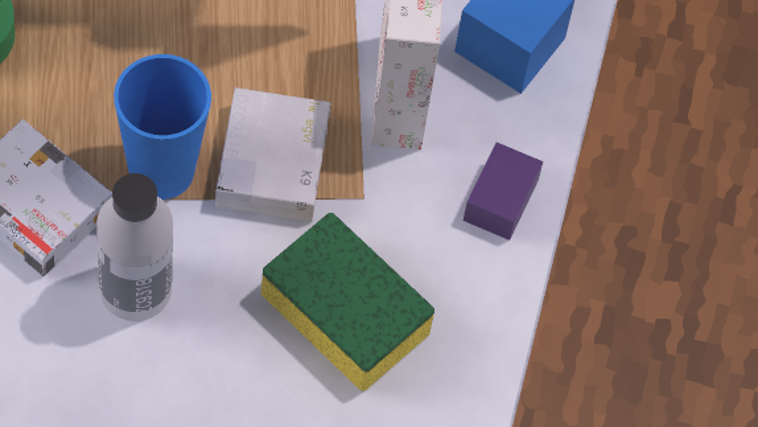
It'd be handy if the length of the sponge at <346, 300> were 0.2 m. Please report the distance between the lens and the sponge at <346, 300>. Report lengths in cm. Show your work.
Real size ≈ 11.1 cm
Edges: (290, 246), (404, 356)
Apparent size = √((404 - 290)² + (356 - 246)²) = 158 px
Focal length ≈ 2990 px
Distance from the camera = focal length · real size / apparent size = 2990 · 11.1 / 158 = 210.1 cm
